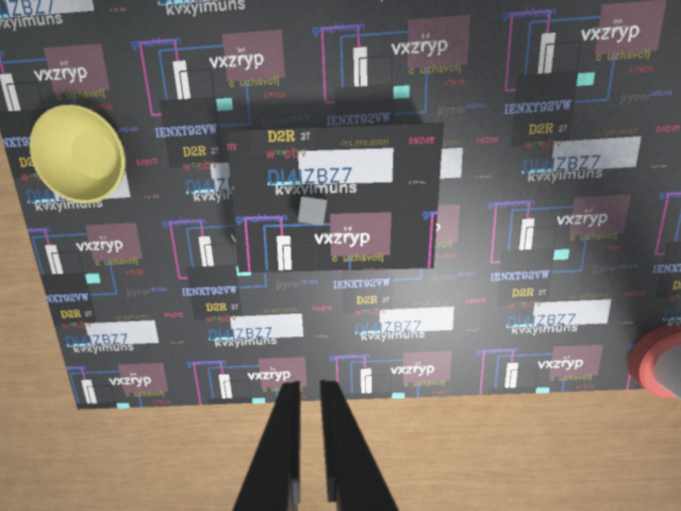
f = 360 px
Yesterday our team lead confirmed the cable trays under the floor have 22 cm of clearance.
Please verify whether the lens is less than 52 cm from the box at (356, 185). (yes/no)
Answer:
yes
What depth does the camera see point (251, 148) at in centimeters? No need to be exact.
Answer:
~33 cm
